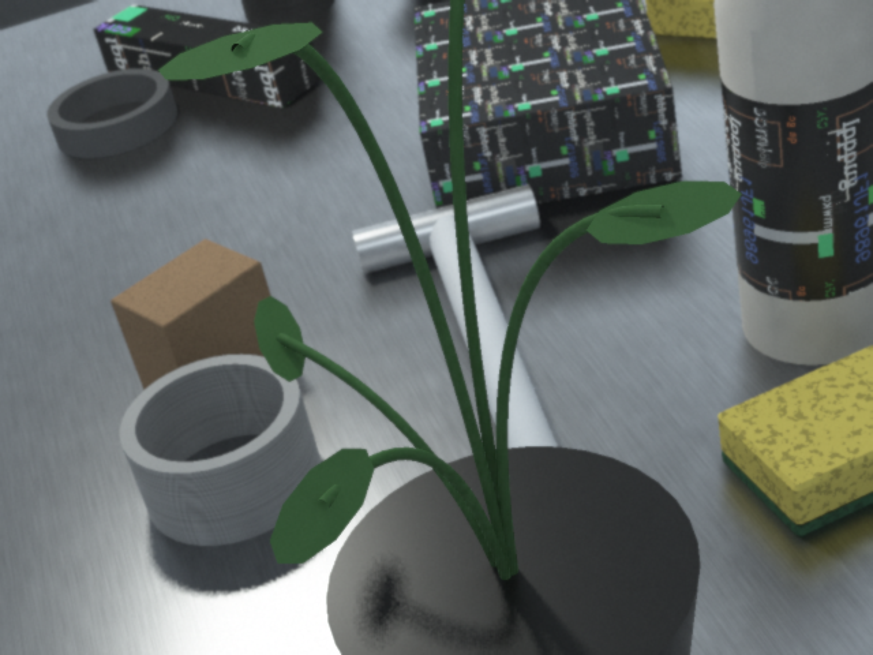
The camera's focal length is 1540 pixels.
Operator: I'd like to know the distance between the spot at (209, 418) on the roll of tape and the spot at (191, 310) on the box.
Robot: 58 mm
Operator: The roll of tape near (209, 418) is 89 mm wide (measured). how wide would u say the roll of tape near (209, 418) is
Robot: 89 mm
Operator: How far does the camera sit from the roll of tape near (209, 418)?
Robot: 813 mm
